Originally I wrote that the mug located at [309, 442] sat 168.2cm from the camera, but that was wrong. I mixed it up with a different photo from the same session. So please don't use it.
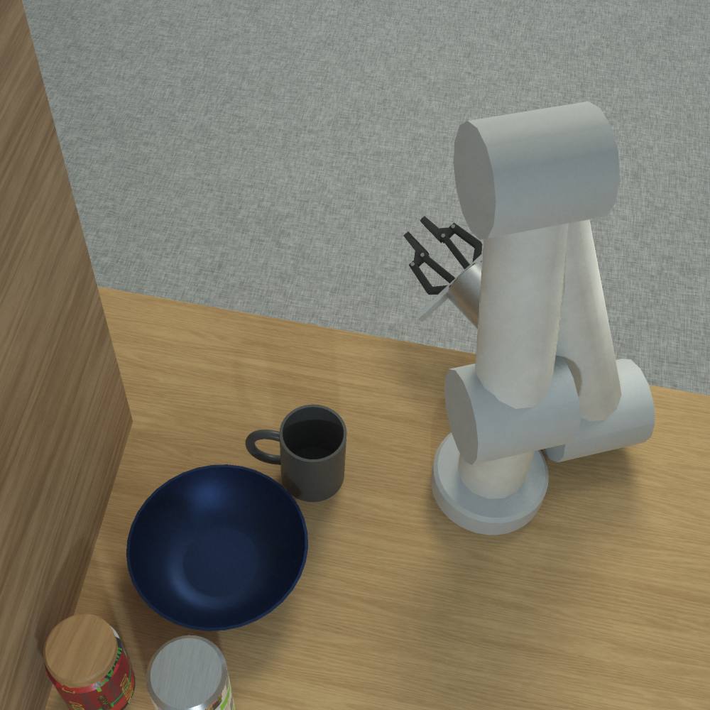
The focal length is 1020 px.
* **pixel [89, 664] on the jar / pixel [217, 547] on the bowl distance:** 20.6cm
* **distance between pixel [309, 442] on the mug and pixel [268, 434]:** 7.7cm
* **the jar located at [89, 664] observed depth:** 84.3cm
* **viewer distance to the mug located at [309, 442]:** 108.5cm
